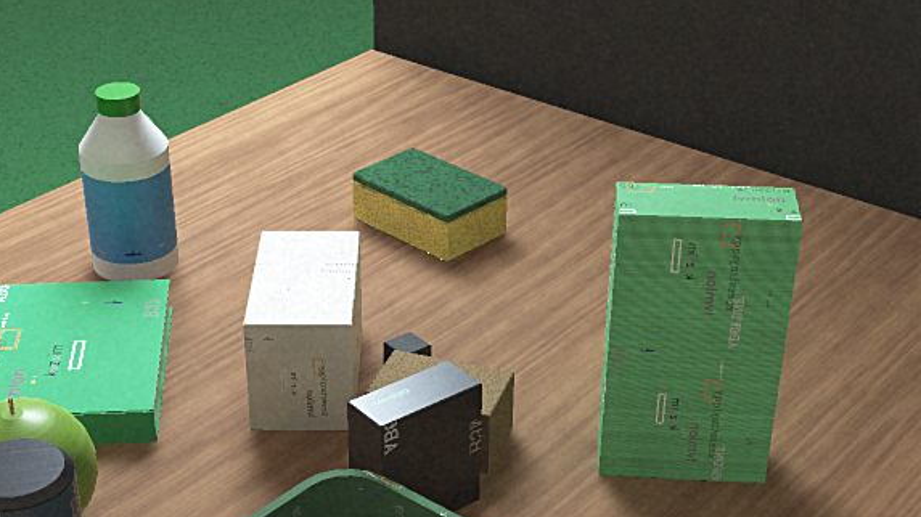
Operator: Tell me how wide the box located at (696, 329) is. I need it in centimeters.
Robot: Approx. 9.8 cm.
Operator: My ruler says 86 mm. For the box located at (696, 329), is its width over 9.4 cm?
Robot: No.
